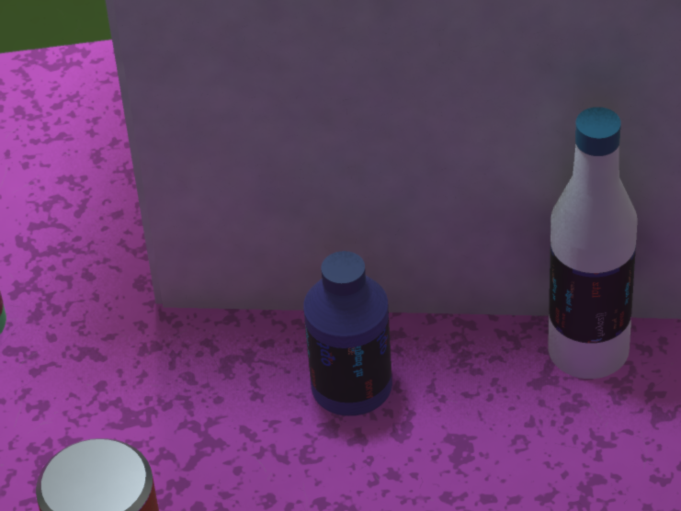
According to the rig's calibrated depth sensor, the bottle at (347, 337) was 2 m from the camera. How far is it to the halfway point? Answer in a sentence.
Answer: Going by the figure you gave, it's 1 m.
